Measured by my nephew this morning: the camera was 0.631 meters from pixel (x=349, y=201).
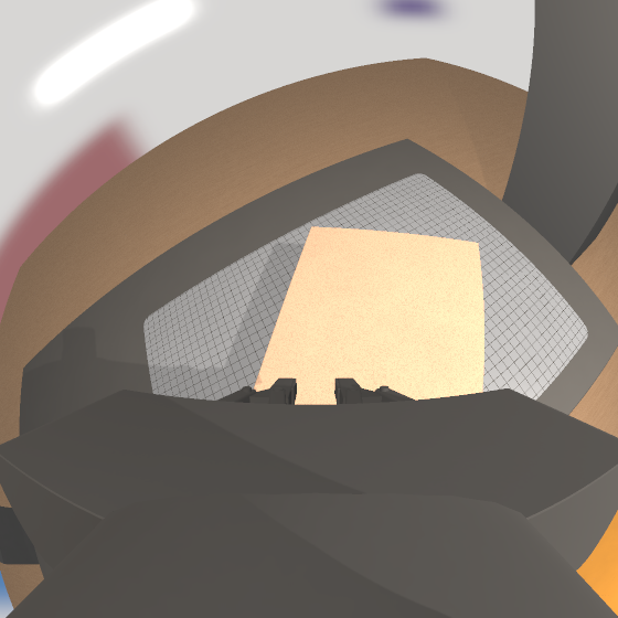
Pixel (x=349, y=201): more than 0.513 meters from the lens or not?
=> Yes.
